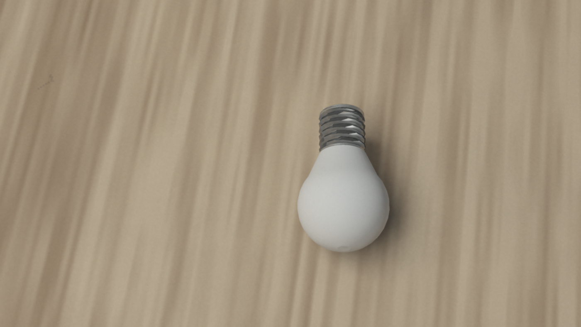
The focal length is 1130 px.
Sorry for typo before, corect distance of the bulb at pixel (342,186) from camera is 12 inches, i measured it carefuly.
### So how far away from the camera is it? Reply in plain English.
The range from the camera to the bulb at pixel (342,186) is 12 inches.

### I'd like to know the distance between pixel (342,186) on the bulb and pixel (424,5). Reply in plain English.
Going straight from pixel (342,186) on the bulb to pixel (424,5) covers 3.4 inches.

